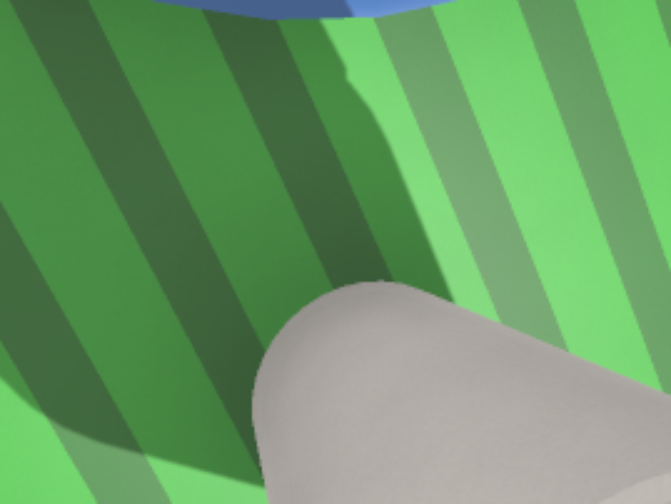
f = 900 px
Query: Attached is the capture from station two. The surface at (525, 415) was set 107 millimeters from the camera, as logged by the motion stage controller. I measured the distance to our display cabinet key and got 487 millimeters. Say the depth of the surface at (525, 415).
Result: 107 millimeters
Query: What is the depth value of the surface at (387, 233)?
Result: 195 millimeters
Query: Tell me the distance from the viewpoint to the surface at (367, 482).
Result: 115 millimeters
